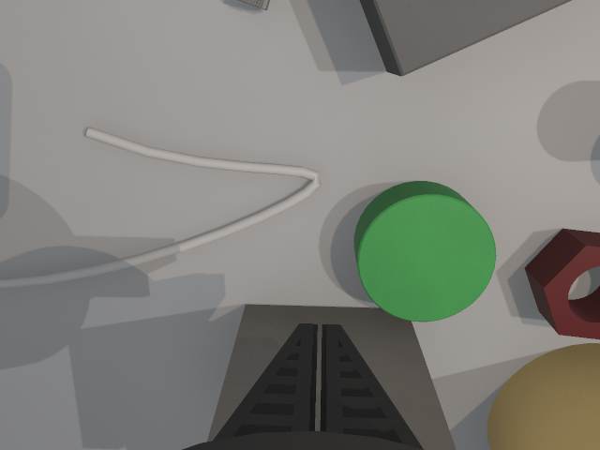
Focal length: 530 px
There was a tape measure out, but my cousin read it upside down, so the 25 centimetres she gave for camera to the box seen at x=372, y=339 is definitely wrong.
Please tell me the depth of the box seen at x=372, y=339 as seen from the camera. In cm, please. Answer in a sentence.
The box seen at x=372, y=339 is at a depth of 20.5 centimeters.

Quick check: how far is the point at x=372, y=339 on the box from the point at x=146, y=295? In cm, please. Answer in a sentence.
The 3D distance between the point at x=372, y=339 on the box and the point at x=146, y=295 comes to 10.1 centimeters.

